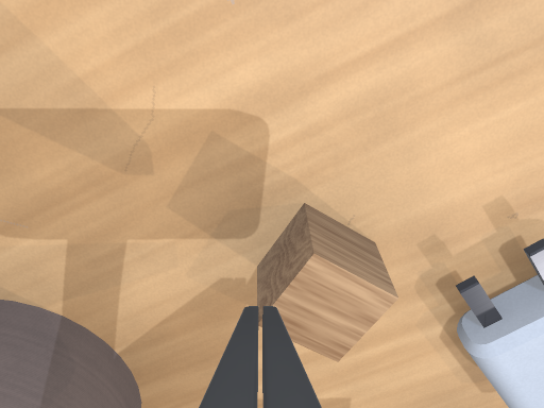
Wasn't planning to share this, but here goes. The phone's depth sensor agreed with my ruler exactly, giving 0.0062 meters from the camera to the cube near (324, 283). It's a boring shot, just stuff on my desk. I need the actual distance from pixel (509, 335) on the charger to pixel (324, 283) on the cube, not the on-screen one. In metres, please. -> roughly 0.065 meters
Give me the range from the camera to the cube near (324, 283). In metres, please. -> I think there's been a mix-up: it looks like 0.114 meters, not 0.0062 meters.
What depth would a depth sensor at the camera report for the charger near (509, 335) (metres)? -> roughly 0.135 meters
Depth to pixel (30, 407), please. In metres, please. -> roughly 0.122 meters
